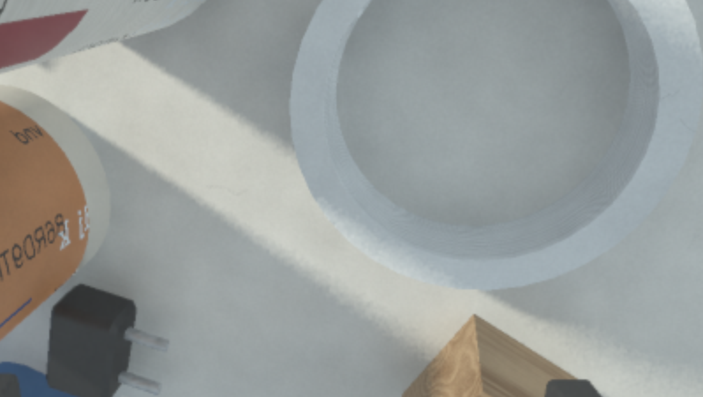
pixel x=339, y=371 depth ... 21.6 centimeters
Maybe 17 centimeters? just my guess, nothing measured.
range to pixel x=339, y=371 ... 21.6 centimeters
